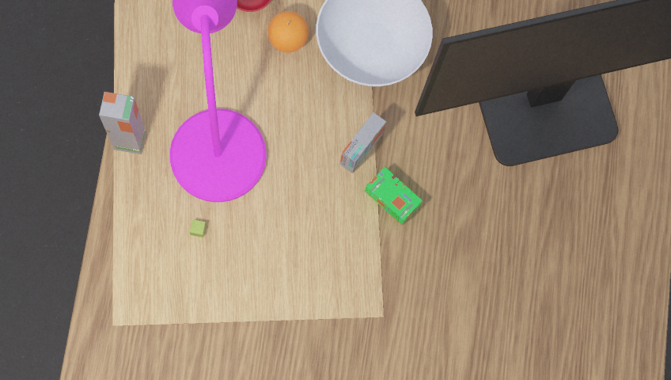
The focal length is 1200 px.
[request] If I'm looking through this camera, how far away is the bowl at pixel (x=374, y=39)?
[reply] Roughly 2.06 meters from the viewpoint.
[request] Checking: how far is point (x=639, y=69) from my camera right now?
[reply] Its depth is about 2.08 meters.
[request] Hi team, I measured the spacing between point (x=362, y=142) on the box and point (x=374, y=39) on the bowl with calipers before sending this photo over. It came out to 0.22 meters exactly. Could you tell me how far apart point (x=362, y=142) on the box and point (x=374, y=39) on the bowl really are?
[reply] The stated value is 0.22 meters.
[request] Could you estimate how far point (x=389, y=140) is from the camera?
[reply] That's 2.02 meters.
